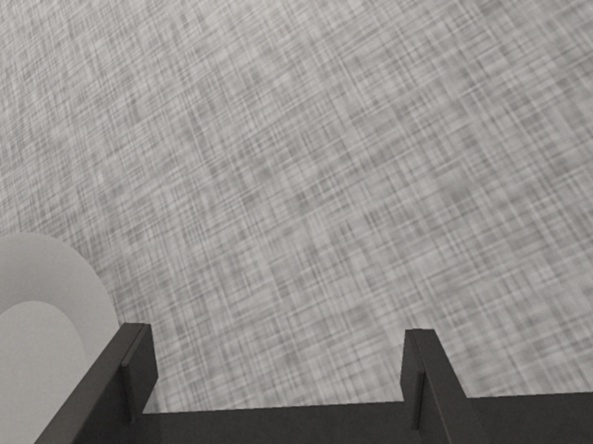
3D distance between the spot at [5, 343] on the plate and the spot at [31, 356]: 2 cm
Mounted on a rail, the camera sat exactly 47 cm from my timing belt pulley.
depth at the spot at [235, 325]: 21 cm
